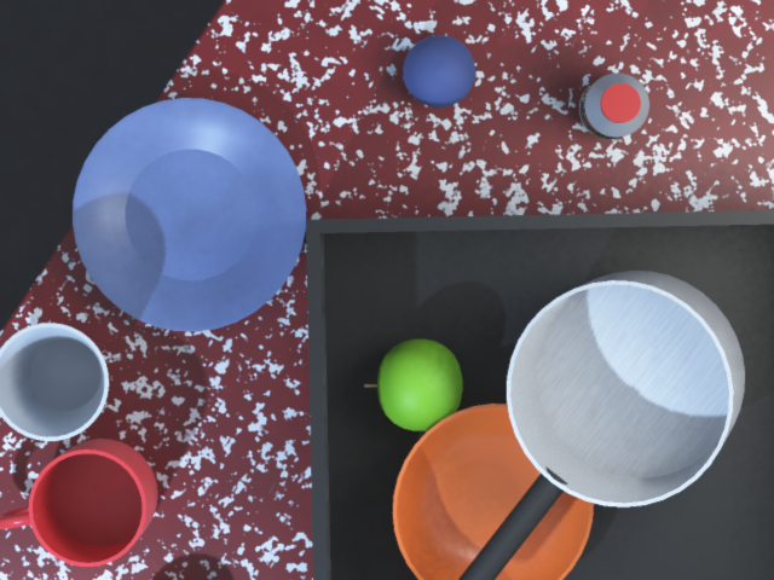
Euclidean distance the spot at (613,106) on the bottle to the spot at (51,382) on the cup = 0.5 m
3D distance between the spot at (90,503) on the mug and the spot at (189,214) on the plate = 0.24 m
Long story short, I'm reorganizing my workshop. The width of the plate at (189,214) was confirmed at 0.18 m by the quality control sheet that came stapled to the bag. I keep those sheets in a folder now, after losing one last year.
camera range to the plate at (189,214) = 2.19 m
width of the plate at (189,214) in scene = 0.18 m
